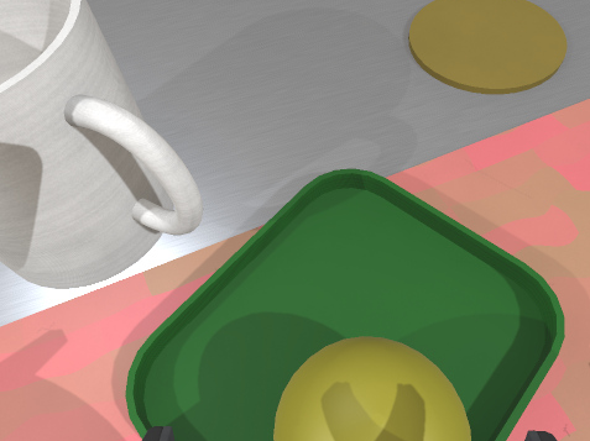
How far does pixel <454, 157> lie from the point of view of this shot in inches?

approx. 9.1 inches

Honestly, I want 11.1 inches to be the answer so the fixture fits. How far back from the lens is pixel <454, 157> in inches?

approx. 9.1 inches

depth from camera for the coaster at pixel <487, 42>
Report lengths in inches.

approx. 10.6 inches

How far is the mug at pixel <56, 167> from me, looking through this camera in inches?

approx. 6 inches

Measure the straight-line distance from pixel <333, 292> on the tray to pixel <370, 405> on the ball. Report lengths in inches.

approx. 3.1 inches

